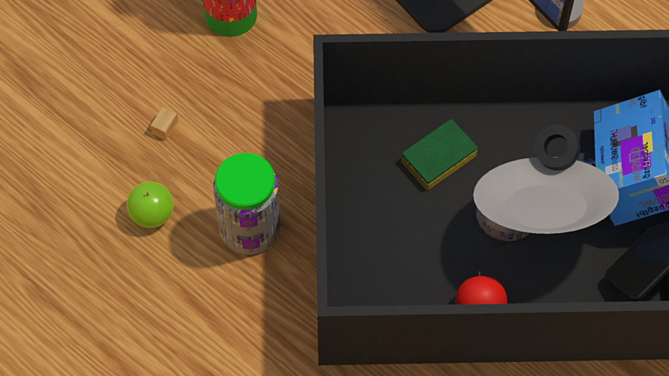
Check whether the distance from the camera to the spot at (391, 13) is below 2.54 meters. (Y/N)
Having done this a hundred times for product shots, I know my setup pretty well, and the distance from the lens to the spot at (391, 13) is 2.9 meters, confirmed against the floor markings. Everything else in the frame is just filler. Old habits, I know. N.
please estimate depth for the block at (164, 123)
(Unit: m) 2.76 meters.
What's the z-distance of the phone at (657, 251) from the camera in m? 2.6 meters.
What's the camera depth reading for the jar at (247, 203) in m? 2.52 meters.
